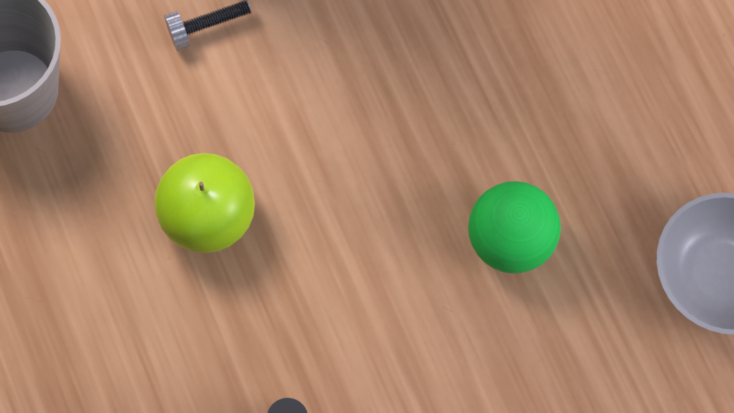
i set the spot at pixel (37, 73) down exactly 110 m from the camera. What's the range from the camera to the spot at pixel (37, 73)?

That 110 m doesn't fit this picture. I'd estimate 106.3cm.

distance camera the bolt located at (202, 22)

106.4cm

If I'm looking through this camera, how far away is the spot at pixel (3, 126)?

103.4cm

